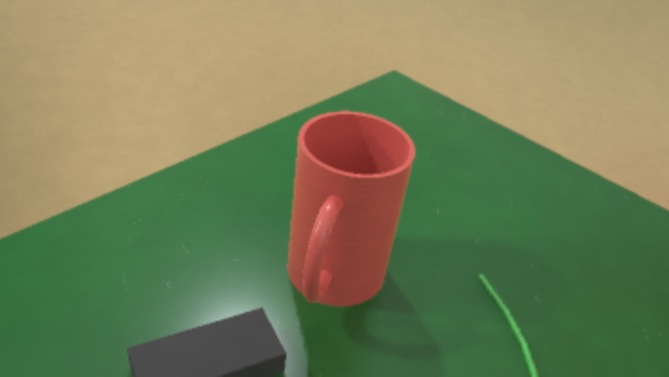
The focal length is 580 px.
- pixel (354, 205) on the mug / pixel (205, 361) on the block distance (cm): 12.2
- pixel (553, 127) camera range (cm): 201.7
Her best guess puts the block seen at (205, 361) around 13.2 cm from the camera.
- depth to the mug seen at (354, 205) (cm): 33.9
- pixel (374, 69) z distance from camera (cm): 219.9
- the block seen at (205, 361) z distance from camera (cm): 32.5
